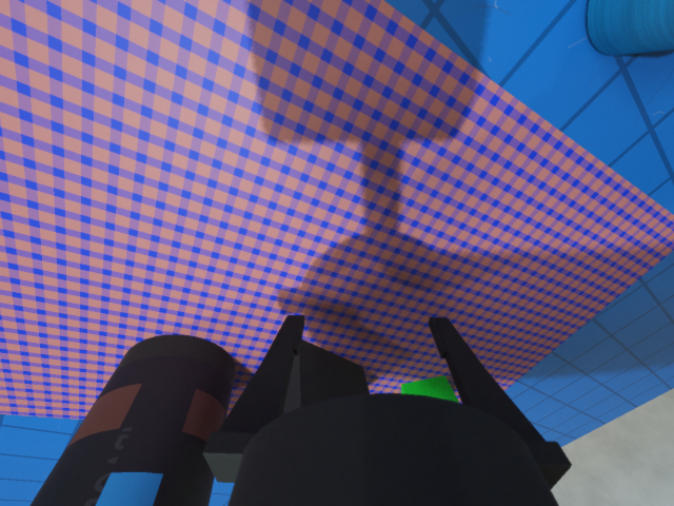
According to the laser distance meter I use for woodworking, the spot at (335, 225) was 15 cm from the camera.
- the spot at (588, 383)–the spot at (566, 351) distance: 9.4 cm.
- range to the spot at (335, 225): 15 cm.
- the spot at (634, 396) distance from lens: 34.6 cm.
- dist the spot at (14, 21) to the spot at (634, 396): 62.6 cm.
